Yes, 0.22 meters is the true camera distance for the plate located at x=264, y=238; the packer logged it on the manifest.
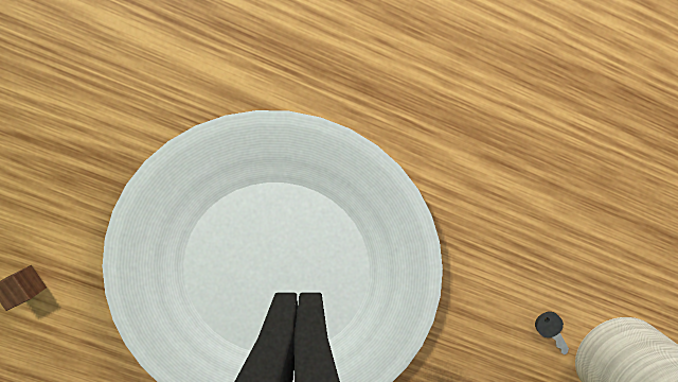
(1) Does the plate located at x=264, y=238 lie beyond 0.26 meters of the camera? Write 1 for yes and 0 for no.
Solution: 0
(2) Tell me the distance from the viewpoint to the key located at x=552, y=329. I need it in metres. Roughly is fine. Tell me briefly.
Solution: 0.24 meters from the camera.
